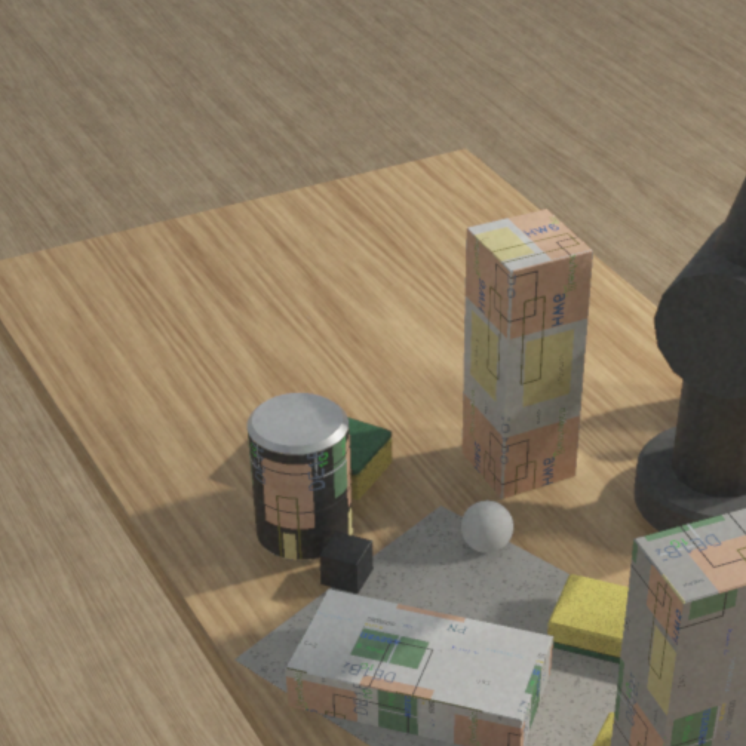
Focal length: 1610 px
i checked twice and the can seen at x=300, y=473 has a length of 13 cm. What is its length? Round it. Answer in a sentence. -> Along its longest axis, the can seen at x=300, y=473 measures 13 cm.
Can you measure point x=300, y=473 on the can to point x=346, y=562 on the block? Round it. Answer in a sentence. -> The straight-line distance between point x=300, y=473 on the can and point x=346, y=562 on the block is 8 cm.
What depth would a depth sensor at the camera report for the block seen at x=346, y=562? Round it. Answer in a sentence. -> The range from the camera to the block seen at x=346, y=562 is 122 cm.
